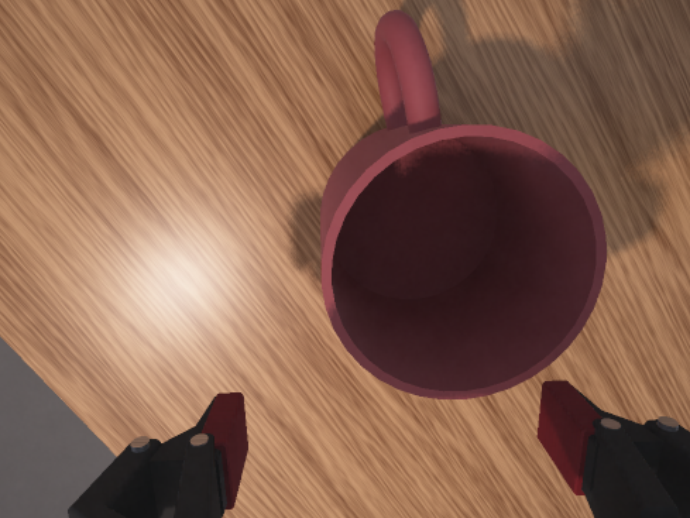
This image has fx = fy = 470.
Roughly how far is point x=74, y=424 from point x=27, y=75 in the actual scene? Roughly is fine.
About 115 cm
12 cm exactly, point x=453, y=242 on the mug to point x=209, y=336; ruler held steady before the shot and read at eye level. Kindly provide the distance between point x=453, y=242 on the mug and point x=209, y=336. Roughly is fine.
12 cm
